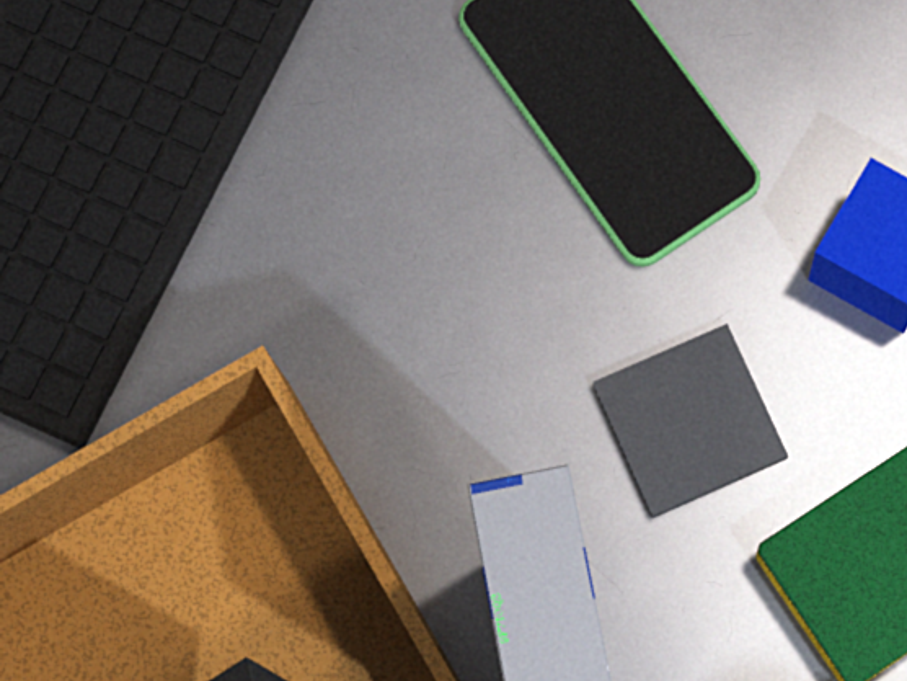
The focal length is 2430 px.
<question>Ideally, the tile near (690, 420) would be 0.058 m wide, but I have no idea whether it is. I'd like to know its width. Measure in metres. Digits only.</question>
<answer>0.066</answer>
